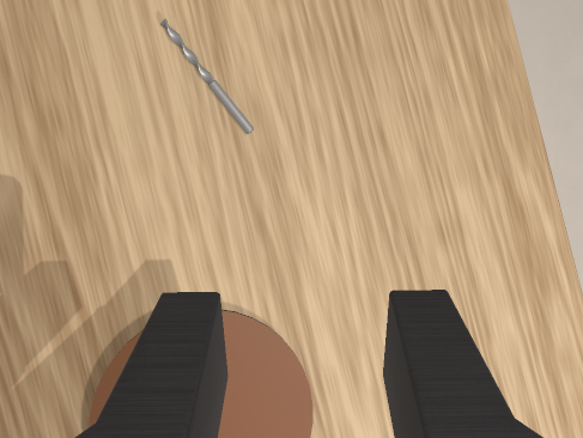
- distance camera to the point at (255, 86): 26 cm
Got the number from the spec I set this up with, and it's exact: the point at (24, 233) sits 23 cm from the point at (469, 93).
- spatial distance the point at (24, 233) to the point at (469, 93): 23 cm
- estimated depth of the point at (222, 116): 26 cm
